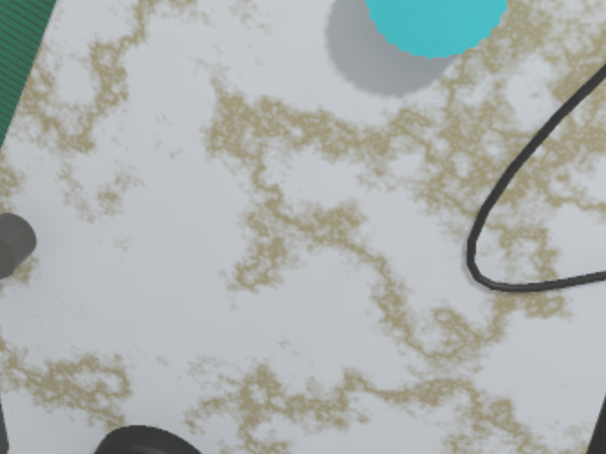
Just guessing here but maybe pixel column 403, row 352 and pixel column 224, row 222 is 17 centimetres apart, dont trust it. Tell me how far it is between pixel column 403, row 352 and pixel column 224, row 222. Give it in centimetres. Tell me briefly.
Measured point to point, pixel column 403, row 352 and pixel column 224, row 222 are 12.1 centimetres apart.
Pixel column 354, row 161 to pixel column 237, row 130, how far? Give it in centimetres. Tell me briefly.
The distance from pixel column 354, row 161 to pixel column 237, row 130 is 6.2 centimetres.
